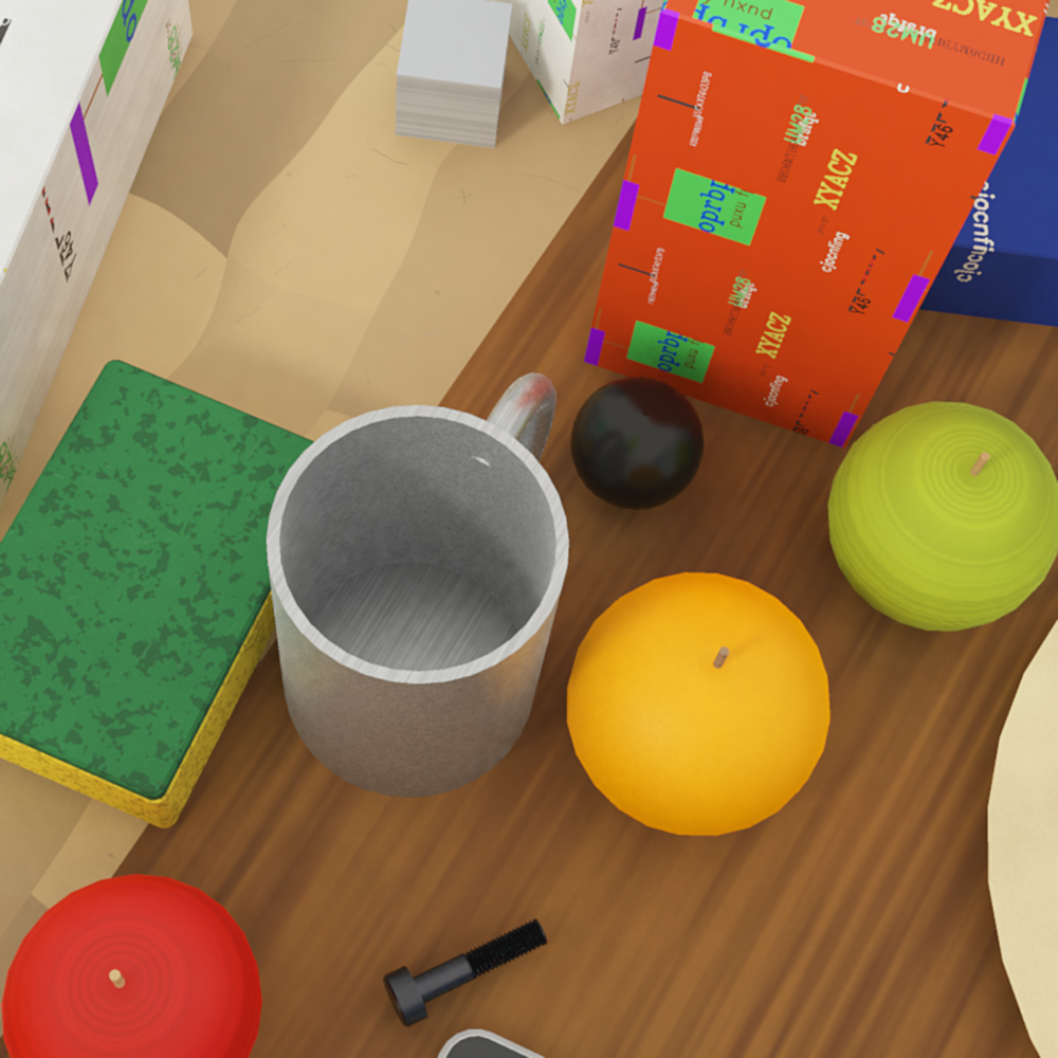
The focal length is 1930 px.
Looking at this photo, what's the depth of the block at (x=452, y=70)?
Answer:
609 mm
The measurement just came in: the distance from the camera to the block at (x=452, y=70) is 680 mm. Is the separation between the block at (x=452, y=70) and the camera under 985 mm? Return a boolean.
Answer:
True
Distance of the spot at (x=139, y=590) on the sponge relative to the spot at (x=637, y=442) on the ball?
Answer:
164 mm
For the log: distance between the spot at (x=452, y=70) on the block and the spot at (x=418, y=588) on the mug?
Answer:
186 mm
